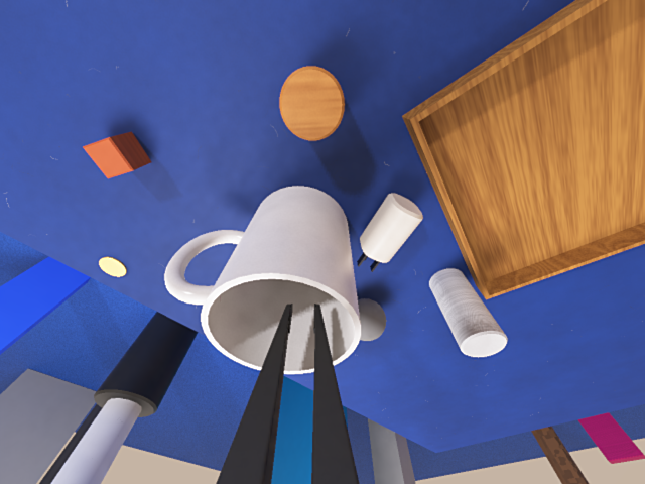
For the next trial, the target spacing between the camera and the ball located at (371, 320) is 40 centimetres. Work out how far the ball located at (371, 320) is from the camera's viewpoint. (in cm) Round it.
~22 centimetres.
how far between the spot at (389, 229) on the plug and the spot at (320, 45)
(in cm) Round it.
~12 centimetres.
